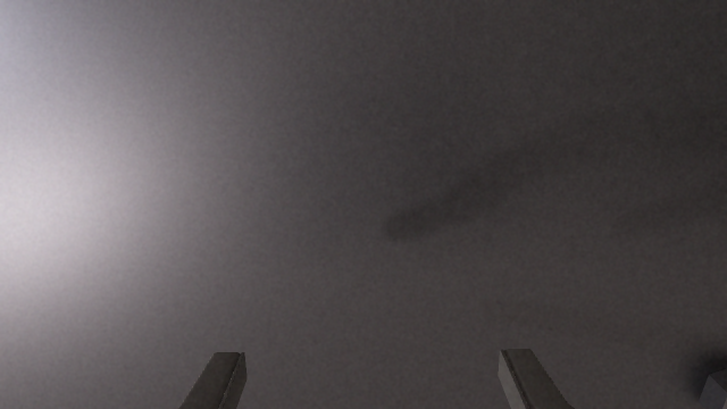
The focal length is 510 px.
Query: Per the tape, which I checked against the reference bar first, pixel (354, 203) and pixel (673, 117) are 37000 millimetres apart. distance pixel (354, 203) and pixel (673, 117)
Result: Roughly 127 millimetres. The 37000 millimetres figure must have the wrong number or unit.
